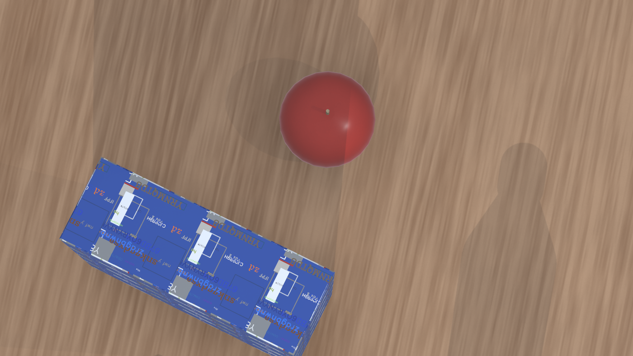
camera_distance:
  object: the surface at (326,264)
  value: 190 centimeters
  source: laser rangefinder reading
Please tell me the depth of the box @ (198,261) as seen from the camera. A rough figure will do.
165 centimeters

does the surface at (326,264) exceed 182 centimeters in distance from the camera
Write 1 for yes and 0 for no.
1

